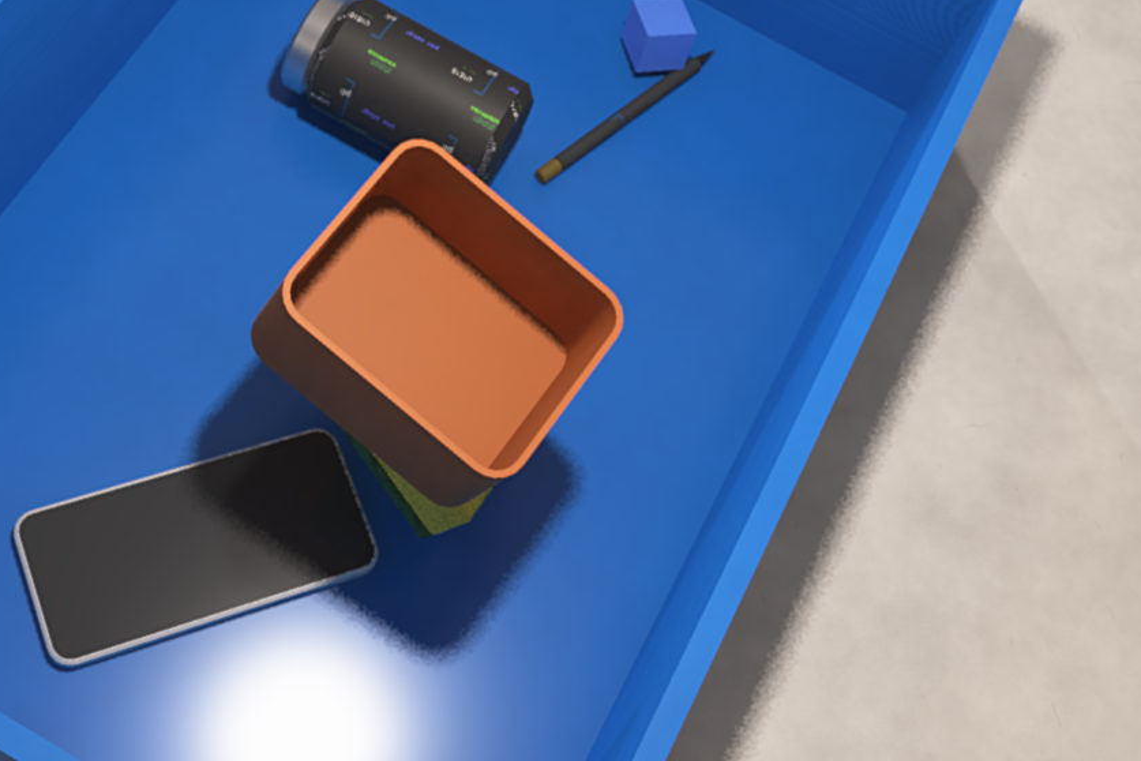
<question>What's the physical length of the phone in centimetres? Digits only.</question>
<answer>15.5</answer>
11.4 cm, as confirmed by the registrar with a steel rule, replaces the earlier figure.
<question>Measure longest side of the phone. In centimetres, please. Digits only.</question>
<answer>11.4</answer>
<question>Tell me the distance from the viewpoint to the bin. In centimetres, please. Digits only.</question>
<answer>61.7</answer>
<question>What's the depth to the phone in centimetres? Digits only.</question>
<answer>63.5</answer>
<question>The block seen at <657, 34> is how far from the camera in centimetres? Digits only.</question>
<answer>75.3</answer>
